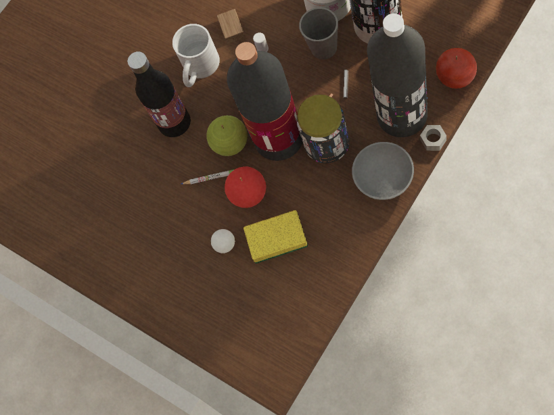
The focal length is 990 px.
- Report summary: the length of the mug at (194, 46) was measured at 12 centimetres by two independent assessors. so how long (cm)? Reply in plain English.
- The stated value is 12 centimetres.
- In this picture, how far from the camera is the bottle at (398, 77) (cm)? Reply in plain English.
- The depth is 186 centimetres.
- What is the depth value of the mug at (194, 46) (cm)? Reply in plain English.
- 225 centimetres.
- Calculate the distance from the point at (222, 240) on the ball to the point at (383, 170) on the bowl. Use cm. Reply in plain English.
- Straight line: 37 centimetres.
